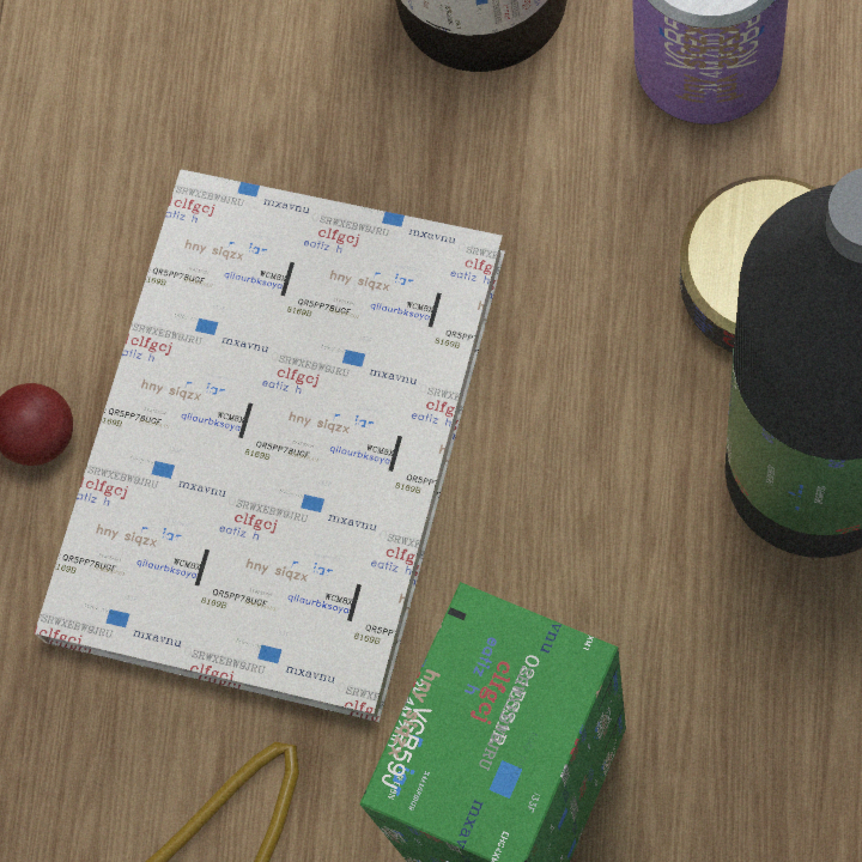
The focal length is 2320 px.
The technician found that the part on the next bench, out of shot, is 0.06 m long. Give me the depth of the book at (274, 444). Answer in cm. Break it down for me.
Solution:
Physical size ≈ 24.4 cm
Opposite edges: (206, 681), (334, 202)
Size in the image = √((334 − 206)² + (681 − 202)²) = 496 px
Depth = focal length × physical size ÷ size in the image = 2320 × 24.4 ÷ 496 = 114.1 cm
